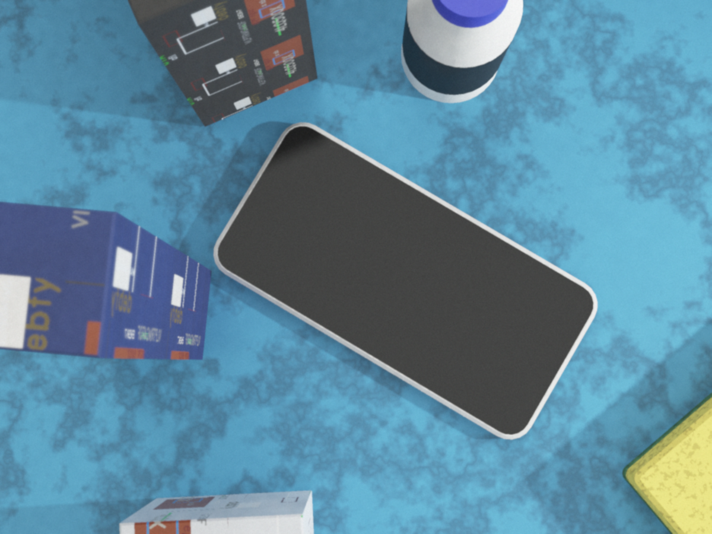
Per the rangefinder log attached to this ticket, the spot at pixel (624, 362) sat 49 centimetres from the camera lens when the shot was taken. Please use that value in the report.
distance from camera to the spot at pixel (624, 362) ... 49 centimetres.
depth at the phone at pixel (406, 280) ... 49 centimetres.
